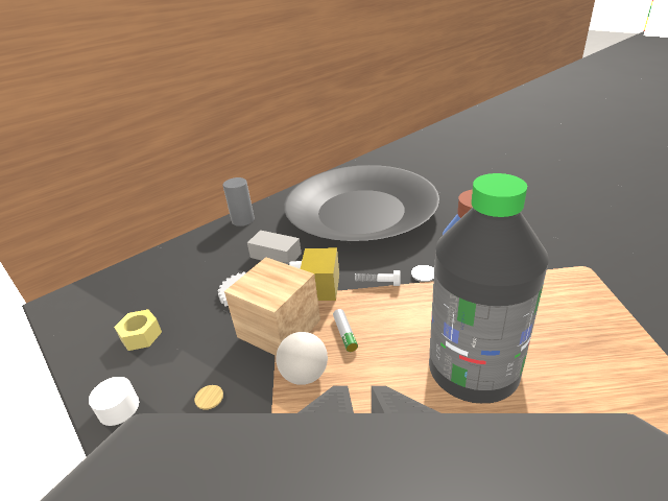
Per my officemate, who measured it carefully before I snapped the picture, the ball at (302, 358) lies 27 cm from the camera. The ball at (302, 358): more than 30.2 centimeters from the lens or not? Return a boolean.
false

